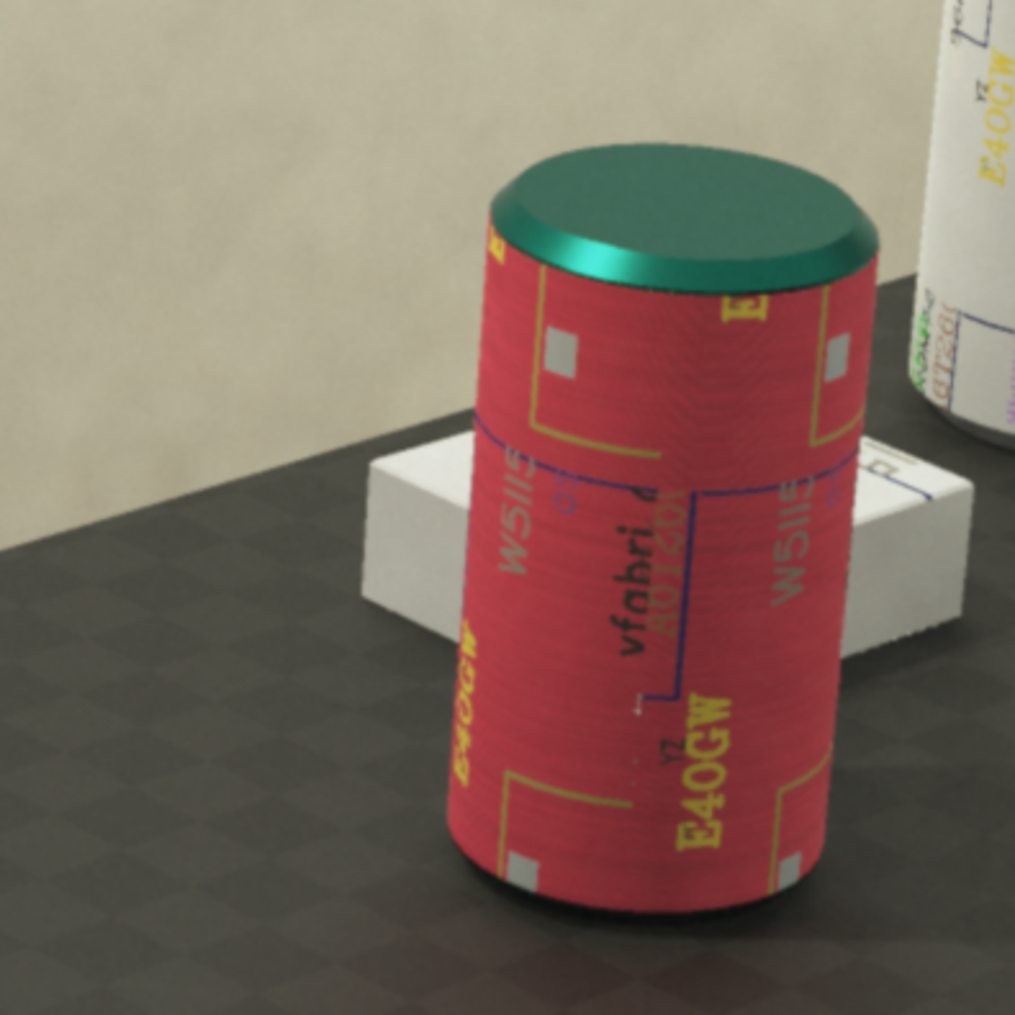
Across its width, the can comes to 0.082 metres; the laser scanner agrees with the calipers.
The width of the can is 0.082 metres.
